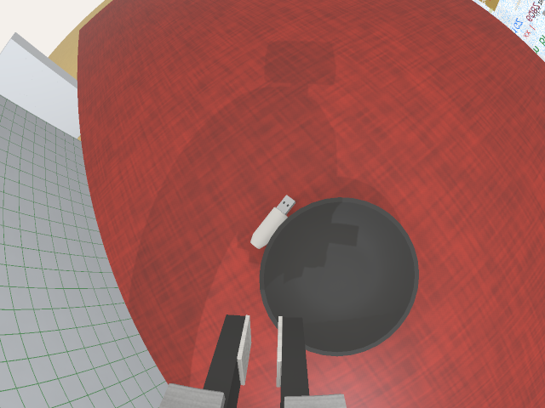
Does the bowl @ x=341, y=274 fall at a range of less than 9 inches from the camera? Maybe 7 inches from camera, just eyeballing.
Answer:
Yep
